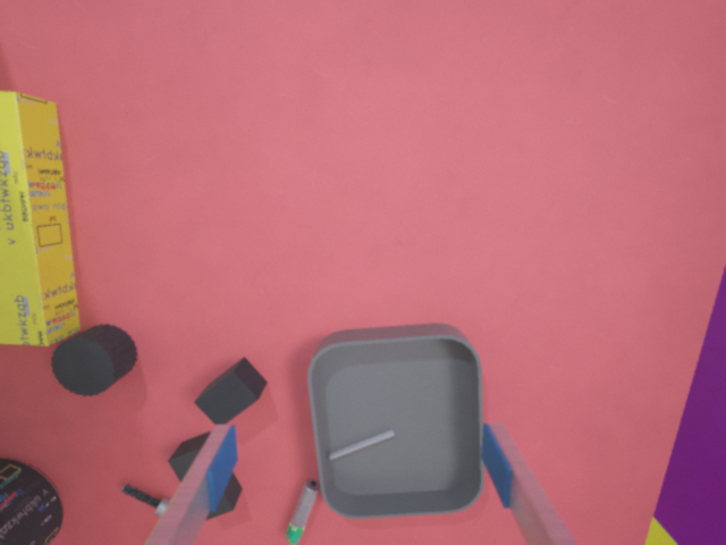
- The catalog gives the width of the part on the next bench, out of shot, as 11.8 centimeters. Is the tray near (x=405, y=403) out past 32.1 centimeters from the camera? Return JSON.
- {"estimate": false}
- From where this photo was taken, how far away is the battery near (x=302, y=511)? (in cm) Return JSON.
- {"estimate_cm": 25.4}
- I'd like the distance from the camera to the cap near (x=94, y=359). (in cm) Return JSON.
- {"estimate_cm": 22}
